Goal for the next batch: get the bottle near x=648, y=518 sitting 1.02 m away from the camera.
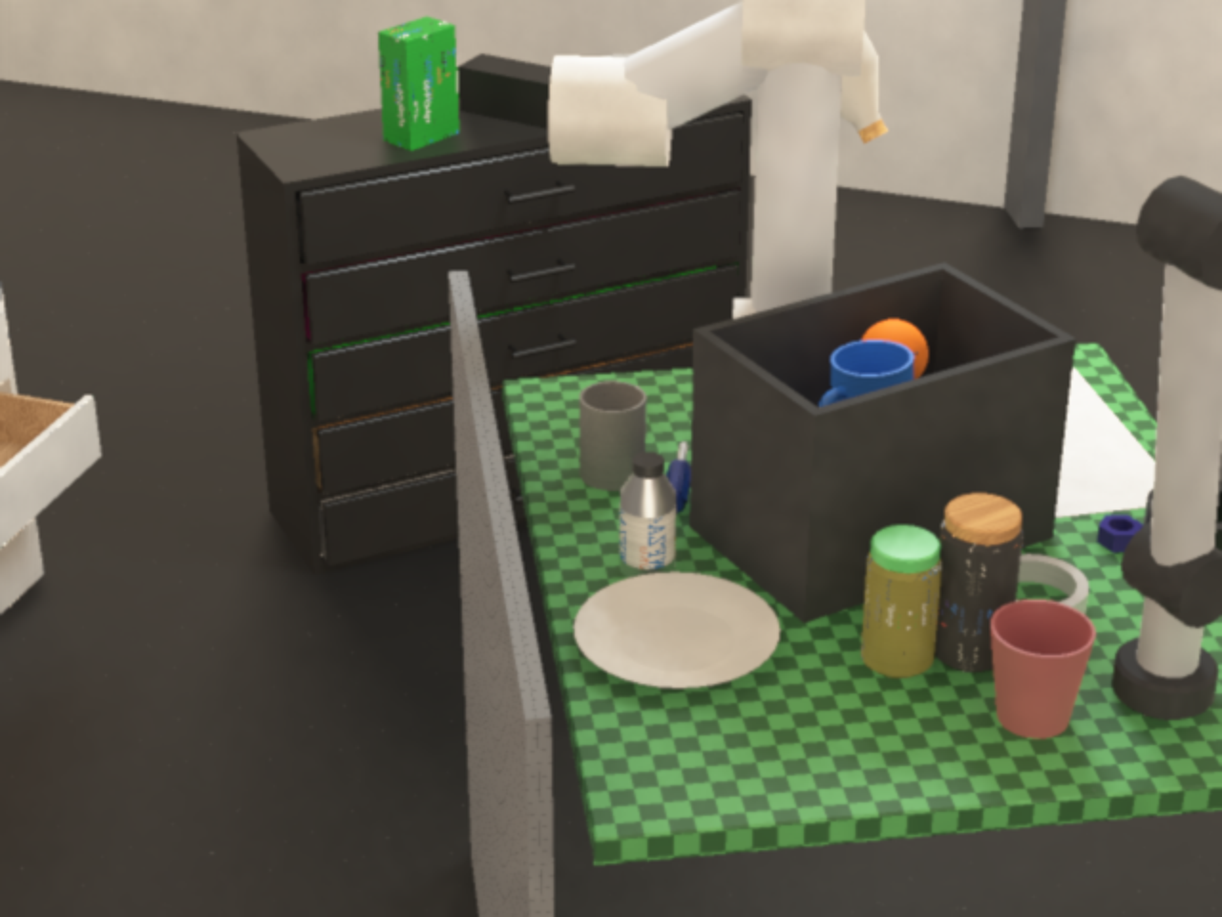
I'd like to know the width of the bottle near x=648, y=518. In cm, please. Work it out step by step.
Depth ~ 210.5 cm
Opposite edges: (621, 514), (674, 514)
Apparent span = 674 - 621 = 53 px
Focal length ~ 2220 px
Actual span = depth * apparent span / focal length = 210.5 * 53 / 2220 = 5.0 cm
